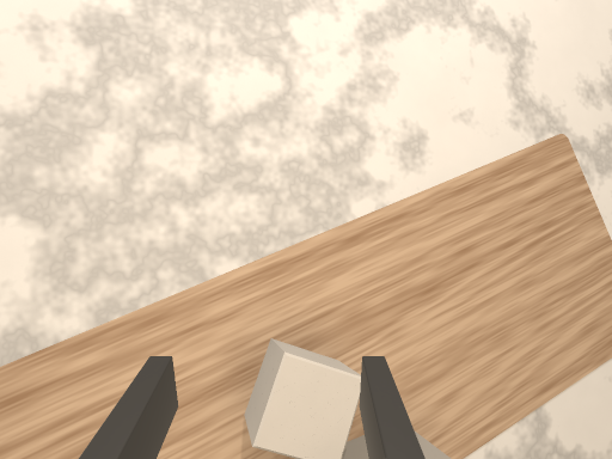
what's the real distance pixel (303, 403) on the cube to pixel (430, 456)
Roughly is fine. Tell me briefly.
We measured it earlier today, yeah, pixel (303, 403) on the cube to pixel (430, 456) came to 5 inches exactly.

5 inches, as you mentioned.

